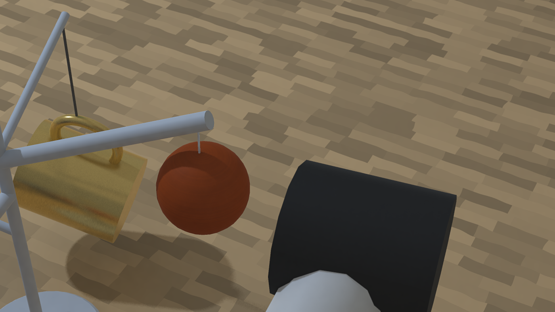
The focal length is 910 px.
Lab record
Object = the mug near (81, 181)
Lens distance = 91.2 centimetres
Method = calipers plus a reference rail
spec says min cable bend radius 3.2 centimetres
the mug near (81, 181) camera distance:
91.2 centimetres
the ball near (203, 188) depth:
68.7 centimetres
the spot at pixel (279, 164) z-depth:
113.6 centimetres
